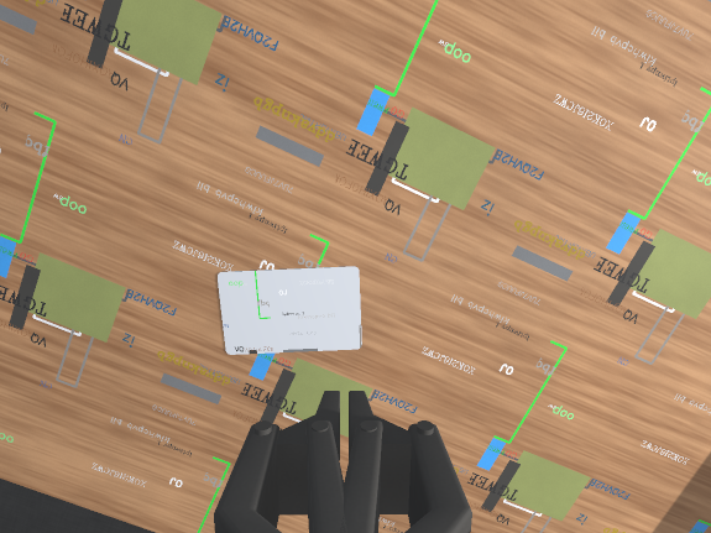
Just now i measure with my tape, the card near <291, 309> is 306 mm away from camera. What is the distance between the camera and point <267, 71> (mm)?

~272 mm

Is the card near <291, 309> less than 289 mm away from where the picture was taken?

no

